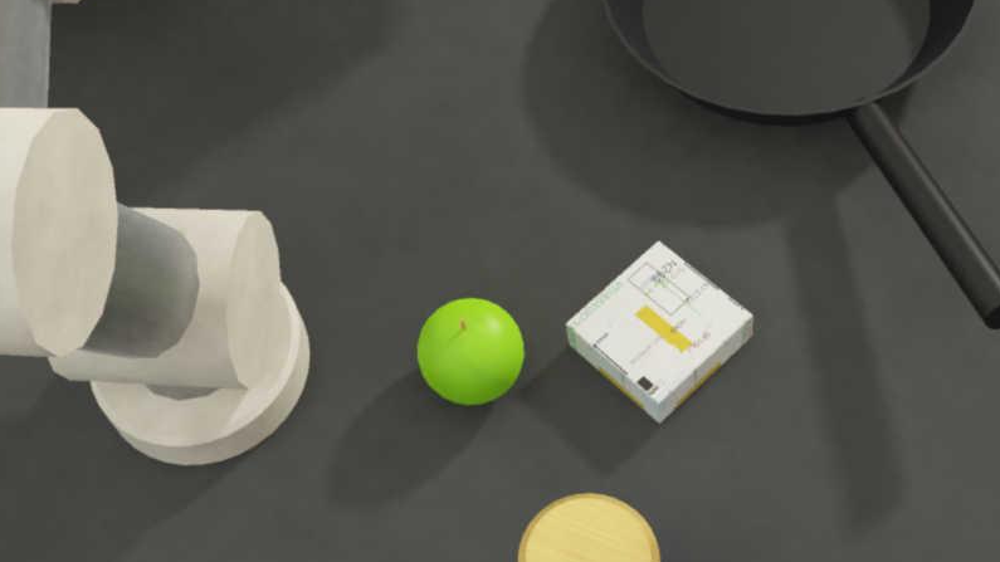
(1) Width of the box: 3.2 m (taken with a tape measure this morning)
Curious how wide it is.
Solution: I think there's been a mix-up: it looks like 3.2 in, not 3.2 m.
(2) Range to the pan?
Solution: 39.7 in.
